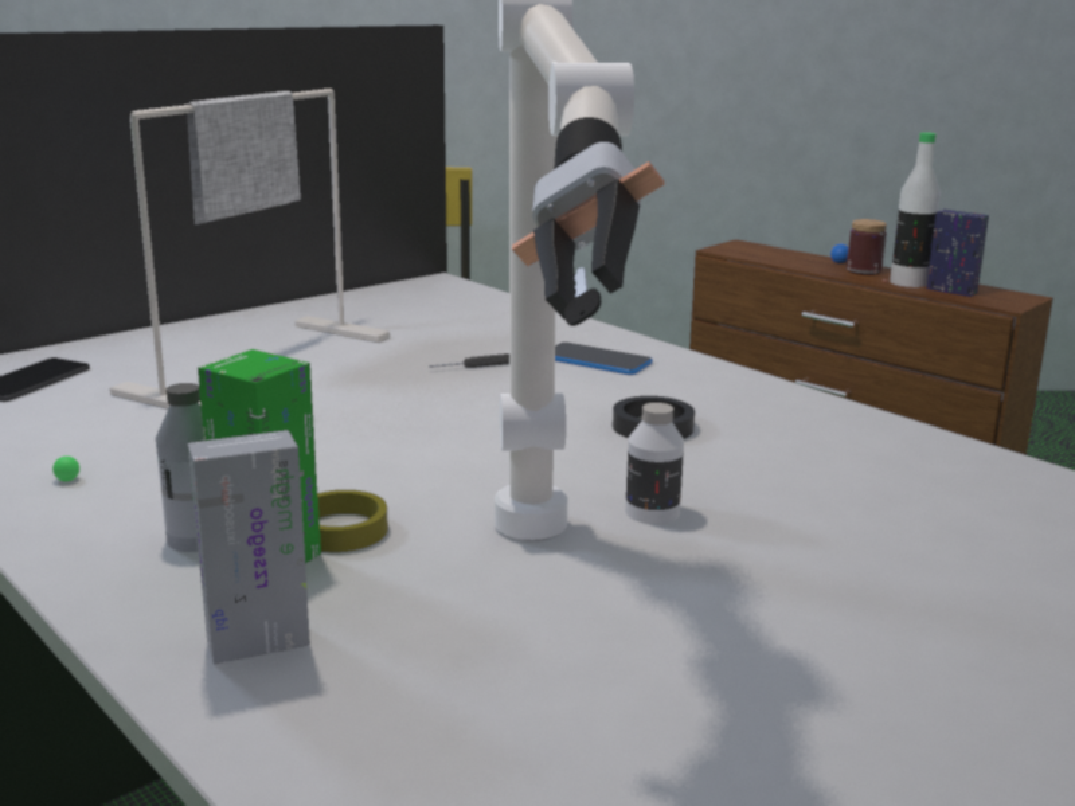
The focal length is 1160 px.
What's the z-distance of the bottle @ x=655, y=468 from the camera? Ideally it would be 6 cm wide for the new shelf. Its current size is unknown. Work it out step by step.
Physical size: about 5.4 cm
Edges: (628, 462), (682, 464)
Size in pixels = sqrt((682 - 628)^2 + (464 - 462)^2) = 54 px
Depth = focal length * physical size / size in pixels = 1160 * 5.4 / 54 = 116.0 cm
